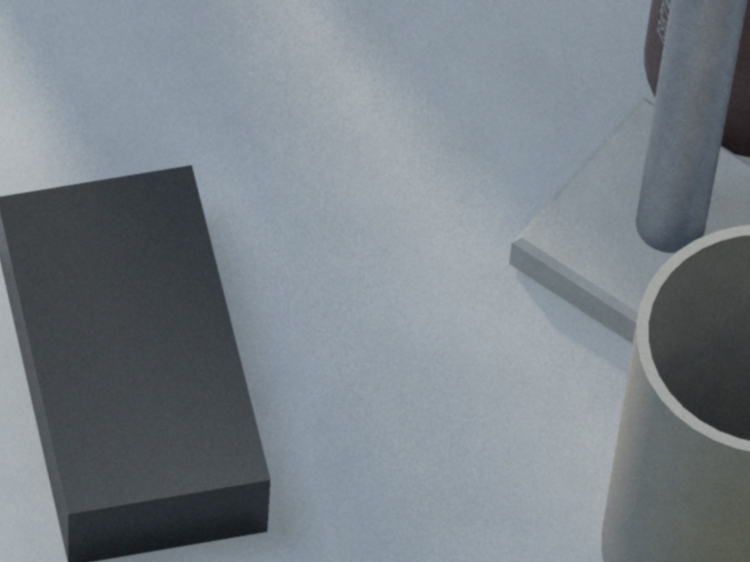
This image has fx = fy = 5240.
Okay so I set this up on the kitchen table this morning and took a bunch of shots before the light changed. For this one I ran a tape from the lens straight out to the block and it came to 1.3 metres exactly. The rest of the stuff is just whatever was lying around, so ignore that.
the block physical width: 0.05 metres
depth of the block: 1.3 metres
